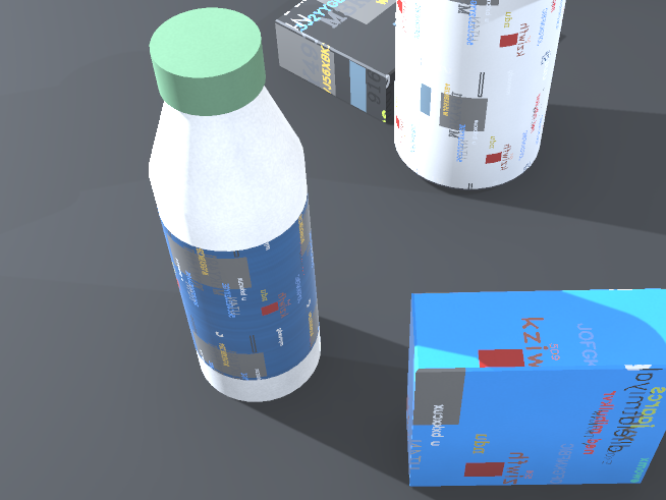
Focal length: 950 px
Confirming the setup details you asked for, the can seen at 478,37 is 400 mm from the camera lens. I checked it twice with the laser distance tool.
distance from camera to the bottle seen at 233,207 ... 311 mm
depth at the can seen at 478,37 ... 400 mm
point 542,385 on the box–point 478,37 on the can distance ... 159 mm
